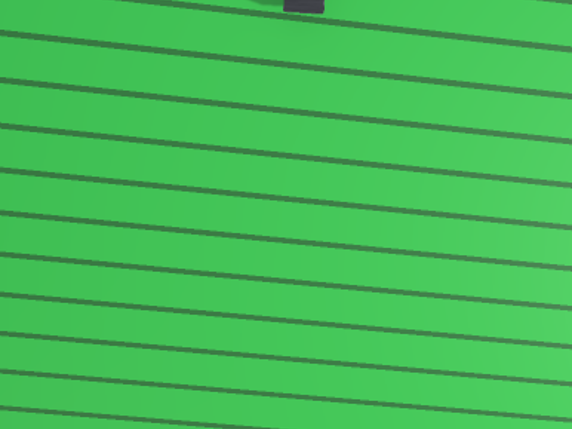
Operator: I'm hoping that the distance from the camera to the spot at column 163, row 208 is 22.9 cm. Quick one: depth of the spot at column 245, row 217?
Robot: 22.8 cm
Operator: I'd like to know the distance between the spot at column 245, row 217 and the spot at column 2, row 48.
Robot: 9 cm
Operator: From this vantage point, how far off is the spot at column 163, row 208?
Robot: 22.7 cm
